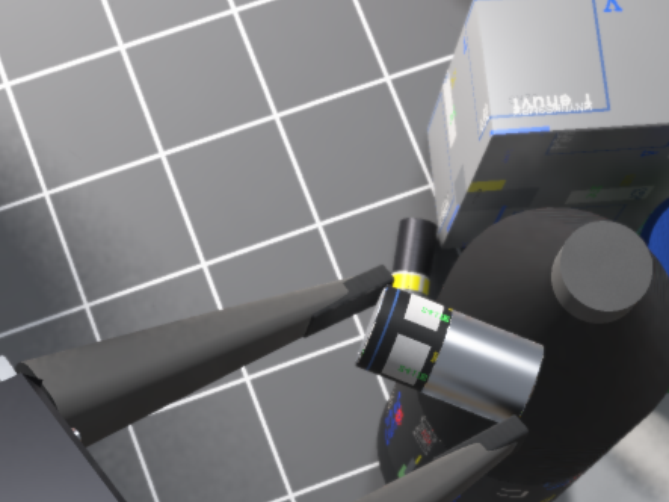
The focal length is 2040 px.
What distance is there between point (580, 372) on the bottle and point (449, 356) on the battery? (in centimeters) As the crow flies, point (580, 372) on the bottle to point (449, 356) on the battery is 10.9 centimetres.
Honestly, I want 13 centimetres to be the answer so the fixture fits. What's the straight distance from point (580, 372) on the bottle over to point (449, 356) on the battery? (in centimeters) A straight line from point (580, 372) on the bottle to point (449, 356) on the battery would be 10.9 centimetres long.
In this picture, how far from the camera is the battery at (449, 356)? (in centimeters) The battery at (449, 356) has a depth from the camera of 59 centimetres.
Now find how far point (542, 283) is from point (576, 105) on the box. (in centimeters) Taking depth into account, point (576, 105) on the box and point (542, 283) are 16.7 centimetres apart.
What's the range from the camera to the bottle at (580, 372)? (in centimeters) The range from the camera to the bottle at (580, 372) is 68.6 centimetres.
